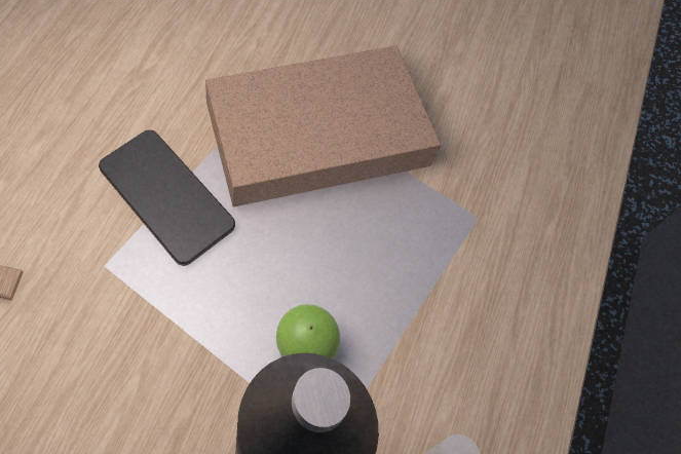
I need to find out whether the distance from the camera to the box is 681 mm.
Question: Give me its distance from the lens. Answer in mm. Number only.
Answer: 789

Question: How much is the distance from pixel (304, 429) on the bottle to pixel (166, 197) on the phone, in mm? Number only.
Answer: 414

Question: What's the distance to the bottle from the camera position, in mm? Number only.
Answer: 394

